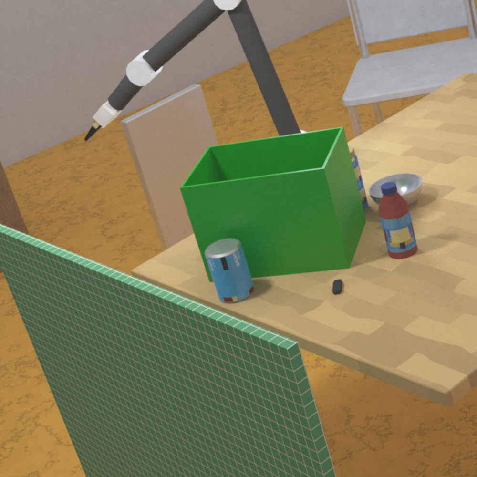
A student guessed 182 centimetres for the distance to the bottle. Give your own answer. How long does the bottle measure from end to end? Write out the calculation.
Distance from the camera ≈ 213.7 cm
Opposite edges: (387, 182), (404, 258)
Span in the image = √((404 - 387)² + (258 - 182)²) = 78 px
Focal length ≈ 1100 px
True span = distance from the camera × span in the image / focal length = 213.7 × 78 / 1100 = 15.2 cm
